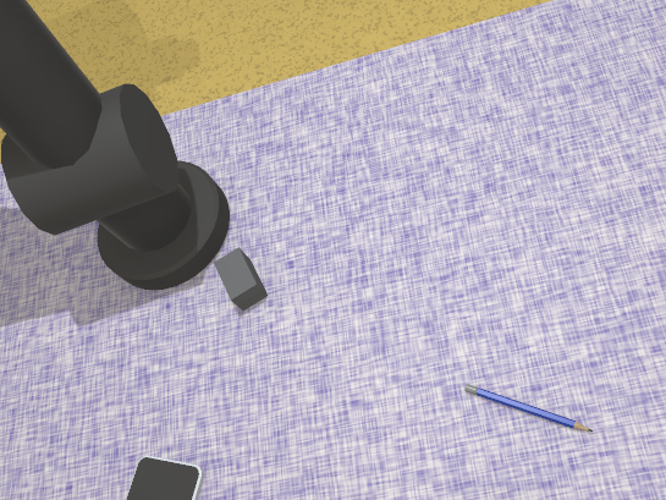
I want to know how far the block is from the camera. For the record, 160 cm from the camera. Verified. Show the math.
Depth = 160.0 cm, as given
There's nothing to calculate: the depth is 160.0 cm.
